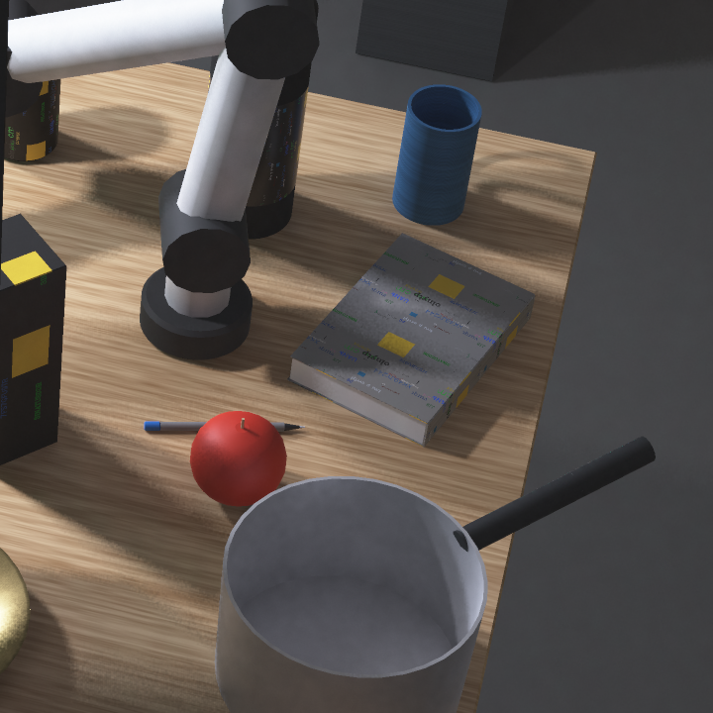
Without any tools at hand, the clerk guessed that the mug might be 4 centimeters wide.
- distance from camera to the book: 233 centimeters.
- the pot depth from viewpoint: 216 centimeters.
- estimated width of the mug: 7 centimeters.
